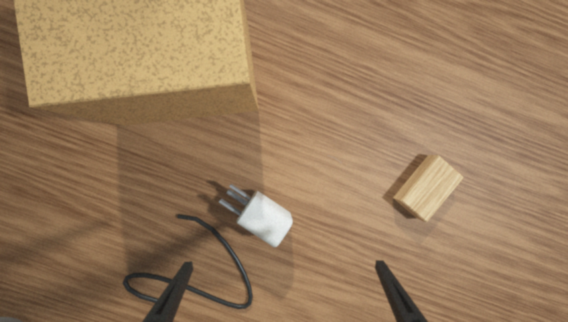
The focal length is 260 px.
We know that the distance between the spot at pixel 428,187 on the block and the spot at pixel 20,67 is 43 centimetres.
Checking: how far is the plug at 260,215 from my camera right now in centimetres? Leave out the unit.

23.5

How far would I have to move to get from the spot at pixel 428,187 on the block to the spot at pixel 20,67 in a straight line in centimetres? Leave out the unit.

43

